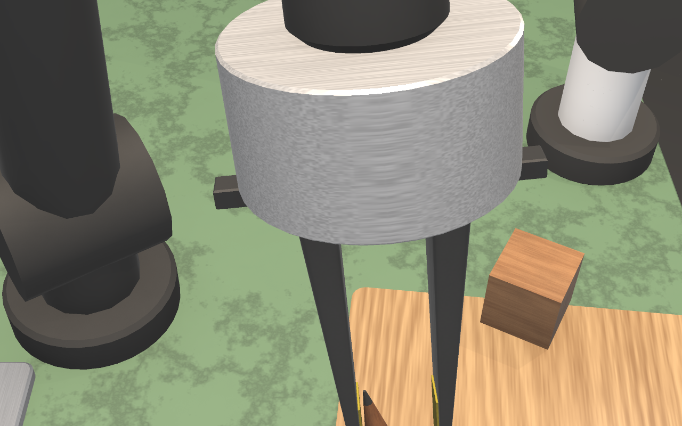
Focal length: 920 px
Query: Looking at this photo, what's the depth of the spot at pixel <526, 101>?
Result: 947 mm
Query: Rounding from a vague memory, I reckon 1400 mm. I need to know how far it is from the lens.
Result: 947 mm
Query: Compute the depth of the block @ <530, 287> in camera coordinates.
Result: 690 mm
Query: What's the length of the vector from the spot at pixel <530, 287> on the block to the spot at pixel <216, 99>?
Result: 406 mm
